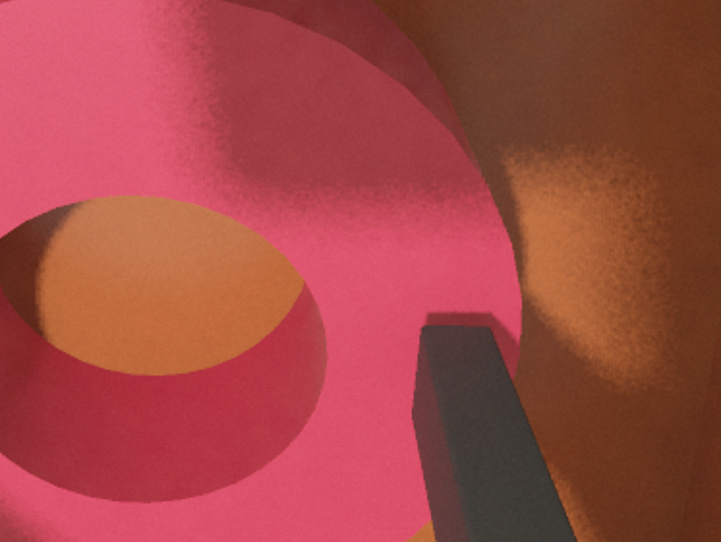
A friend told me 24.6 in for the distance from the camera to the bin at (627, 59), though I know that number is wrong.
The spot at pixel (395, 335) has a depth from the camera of 3.7 in.
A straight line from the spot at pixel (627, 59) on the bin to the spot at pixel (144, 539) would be 2.5 in long.
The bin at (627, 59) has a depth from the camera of 4.1 in.
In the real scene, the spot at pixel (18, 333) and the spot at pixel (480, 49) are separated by 2.1 in, point to point.
